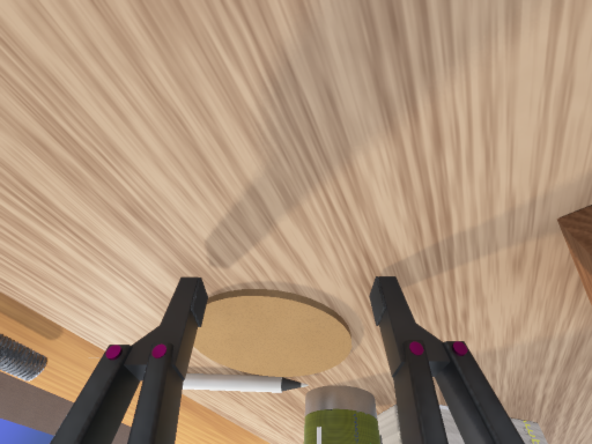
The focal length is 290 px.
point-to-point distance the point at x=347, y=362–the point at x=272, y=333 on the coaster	60 mm
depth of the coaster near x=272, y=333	157 mm
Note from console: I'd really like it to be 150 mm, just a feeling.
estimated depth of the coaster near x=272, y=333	157 mm
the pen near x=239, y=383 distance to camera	201 mm
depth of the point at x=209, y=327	157 mm
